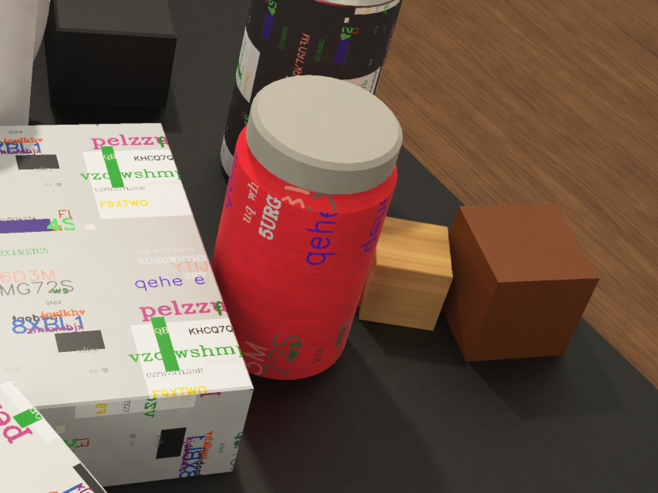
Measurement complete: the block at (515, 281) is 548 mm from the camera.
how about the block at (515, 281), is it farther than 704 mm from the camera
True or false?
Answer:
false
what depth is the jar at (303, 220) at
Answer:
about 480 mm
